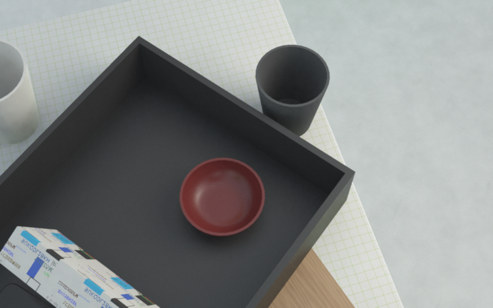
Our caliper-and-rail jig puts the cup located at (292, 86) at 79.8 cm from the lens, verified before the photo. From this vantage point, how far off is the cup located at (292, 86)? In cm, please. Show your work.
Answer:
Depth = 79.8 cm (as stated)
Answer: 79.8 cm
